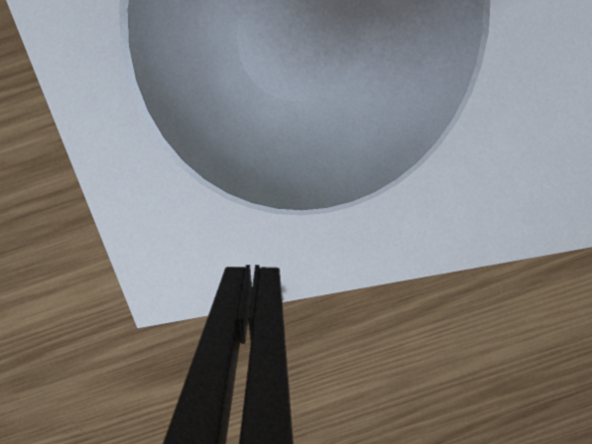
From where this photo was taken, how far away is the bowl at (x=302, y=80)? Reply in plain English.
Measured from the camera, the bowl at (x=302, y=80) is 0.224 m away.
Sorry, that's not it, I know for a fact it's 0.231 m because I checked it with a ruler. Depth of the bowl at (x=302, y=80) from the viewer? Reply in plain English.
Seen from the camera, the bowl at (x=302, y=80) lies at a depth of 0.231 m.
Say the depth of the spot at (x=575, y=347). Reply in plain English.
Seen from the camera, the spot at (x=575, y=347) lies at a depth of 0.41 m.
